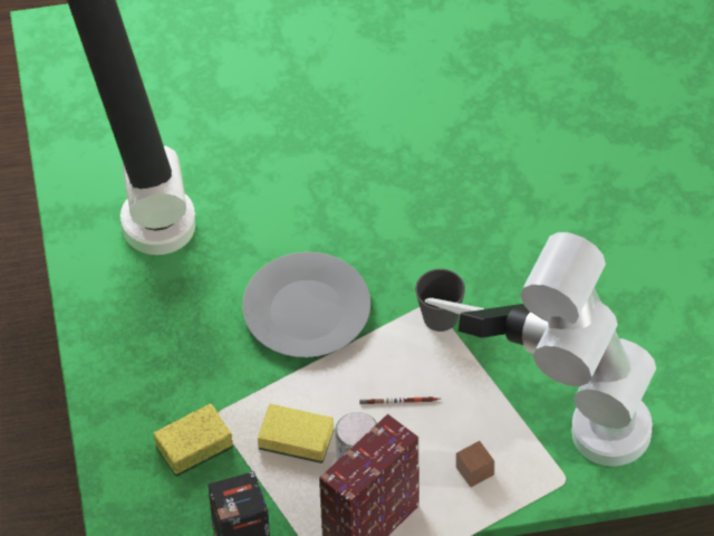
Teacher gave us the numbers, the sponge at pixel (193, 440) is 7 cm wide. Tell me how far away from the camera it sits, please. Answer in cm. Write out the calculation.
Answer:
True size = 7.0 cm (your figure)
Edge pixels: (182, 418), (204, 461)
Size in the image = √((204 − 182)² + (461 − 418)²) = 48 px
Focal length ≈ 3480 px
Depth = focal length × true size ÷ size in the image = 3480 × 7.0 ÷ 48 = 507.5 cm
